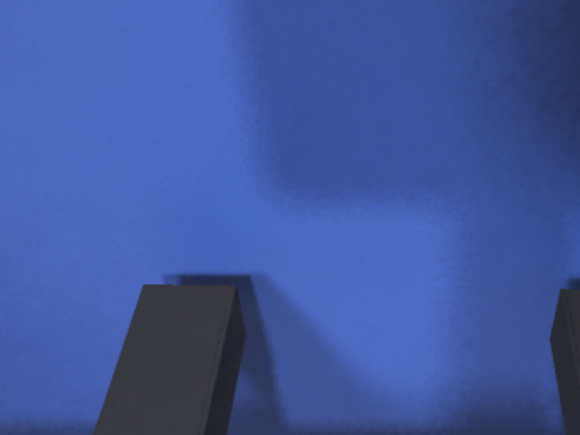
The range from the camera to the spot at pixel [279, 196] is 10.3 cm.
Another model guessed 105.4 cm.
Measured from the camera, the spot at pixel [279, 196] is 10.3 cm away.
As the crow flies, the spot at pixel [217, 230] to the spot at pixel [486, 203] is 3.6 cm.
